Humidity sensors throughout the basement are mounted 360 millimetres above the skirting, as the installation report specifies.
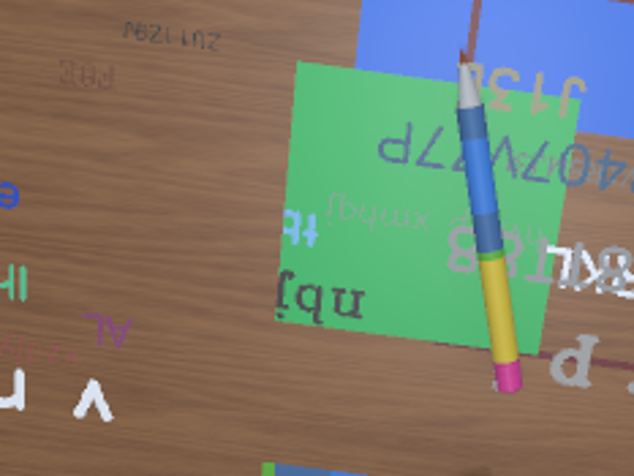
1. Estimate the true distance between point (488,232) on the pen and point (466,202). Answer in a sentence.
A straight line from point (488,232) on the pen to point (466,202) would be 14 millimetres long.
